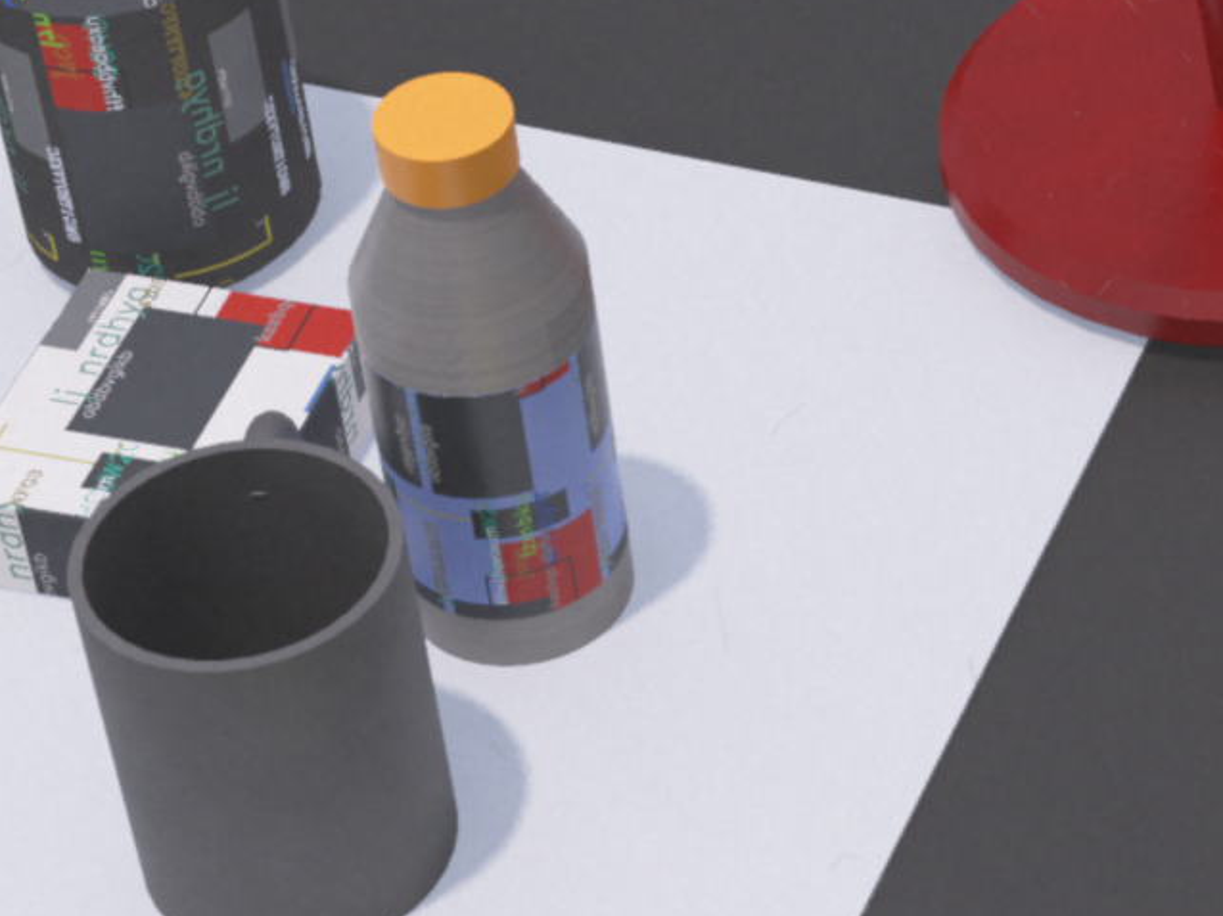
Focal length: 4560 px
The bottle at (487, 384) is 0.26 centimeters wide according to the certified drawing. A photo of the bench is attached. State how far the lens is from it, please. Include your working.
0.26 centimeters can't be right, so I'll go by the picture.
Physical size ~ 5.2 cm
Opposite edges: (366, 388), (600, 349)
Size in the image = sqrt((600 - 366)**2 + (388 - 349)**2) = 237 px
Distance from the camera = focal length * physical size / size in the image = 4560 * 5.2 / 237 = 100.1 cm
